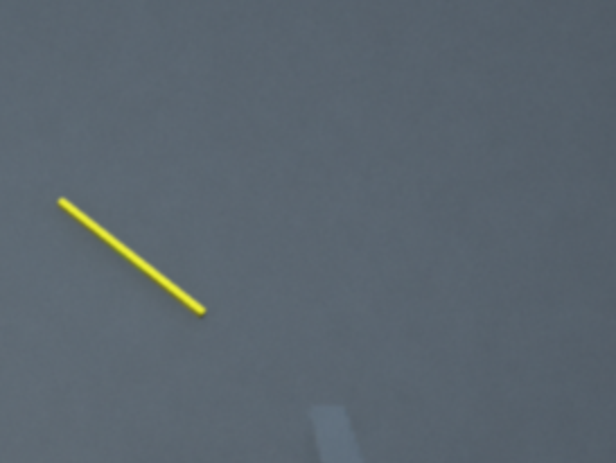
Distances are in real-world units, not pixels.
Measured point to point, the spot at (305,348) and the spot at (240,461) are 1.6 inches apart.
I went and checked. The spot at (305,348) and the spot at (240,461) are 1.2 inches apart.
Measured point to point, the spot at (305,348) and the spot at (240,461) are 1.2 inches apart.
